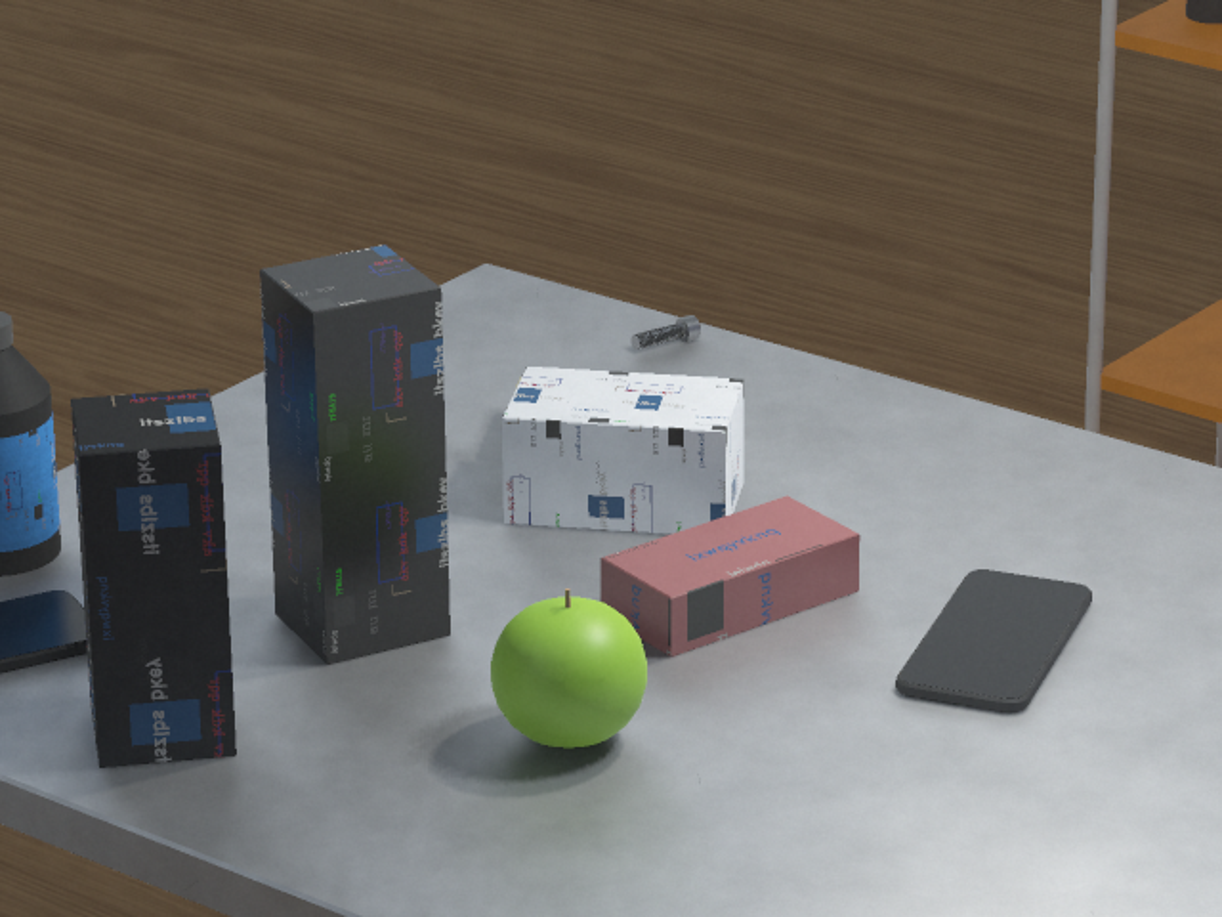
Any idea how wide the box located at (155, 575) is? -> 0.07 m
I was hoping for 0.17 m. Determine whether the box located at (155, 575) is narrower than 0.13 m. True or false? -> true
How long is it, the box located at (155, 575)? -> 0.19 m
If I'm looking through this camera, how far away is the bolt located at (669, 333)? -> 2.68 m
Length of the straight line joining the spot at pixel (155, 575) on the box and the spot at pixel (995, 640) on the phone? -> 0.46 m
